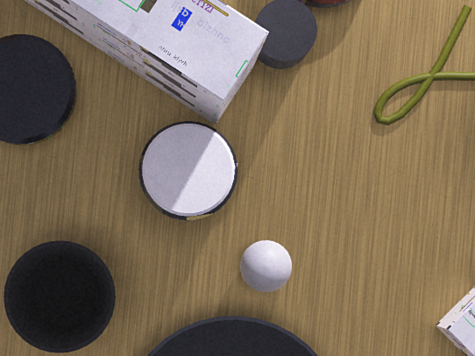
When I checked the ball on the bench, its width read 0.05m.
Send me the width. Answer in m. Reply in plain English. The physical width of the ball comes out to 0.05m.
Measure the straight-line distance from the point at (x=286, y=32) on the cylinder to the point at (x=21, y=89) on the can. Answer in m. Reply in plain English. A straight line from the point at (x=286, y=32) on the cylinder to the point at (x=21, y=89) on the can would be 0.27m long.
